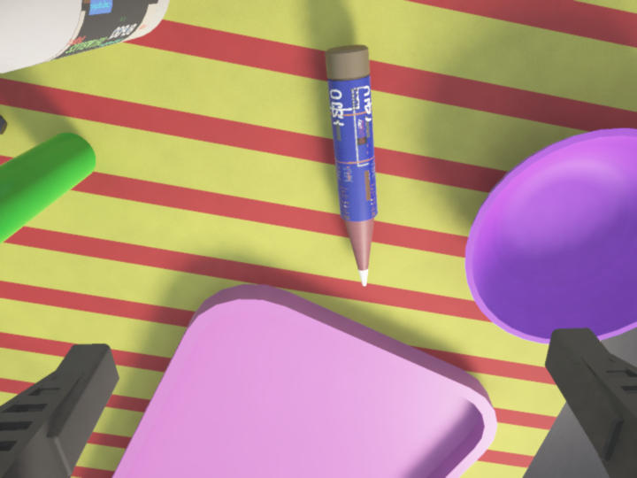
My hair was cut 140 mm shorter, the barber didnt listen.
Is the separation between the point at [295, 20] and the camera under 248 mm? yes
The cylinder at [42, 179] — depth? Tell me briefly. Somewhere near 188 mm.
